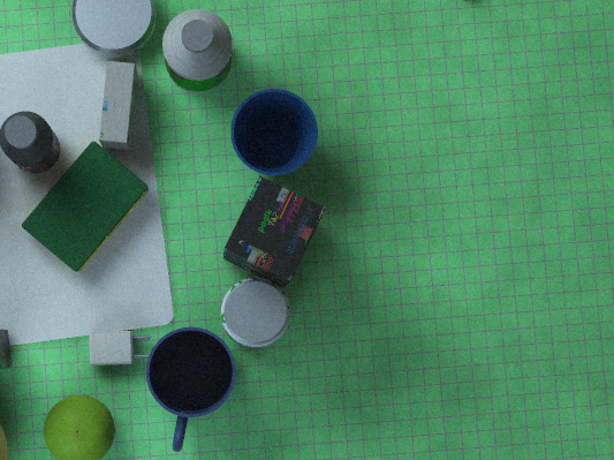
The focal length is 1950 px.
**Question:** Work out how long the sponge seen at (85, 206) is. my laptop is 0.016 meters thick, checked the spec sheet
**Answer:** 0.11 meters.

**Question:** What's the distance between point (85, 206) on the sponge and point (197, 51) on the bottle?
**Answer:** 0.22 meters.

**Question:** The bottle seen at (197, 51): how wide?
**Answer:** 0.06 meters.

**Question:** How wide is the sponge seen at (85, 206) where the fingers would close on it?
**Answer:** 0.08 meters.

